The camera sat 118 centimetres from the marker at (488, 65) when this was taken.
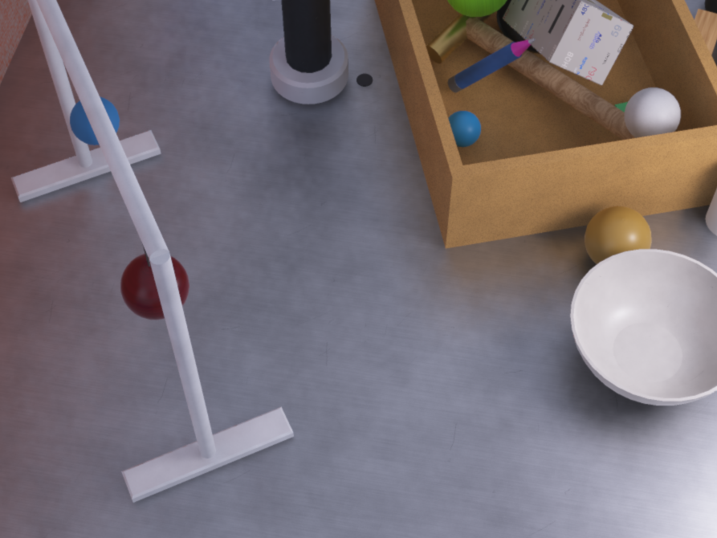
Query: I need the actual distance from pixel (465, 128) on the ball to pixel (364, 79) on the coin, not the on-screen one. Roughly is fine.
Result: About 14 centimetres
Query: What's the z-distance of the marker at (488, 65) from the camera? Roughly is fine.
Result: 118 centimetres
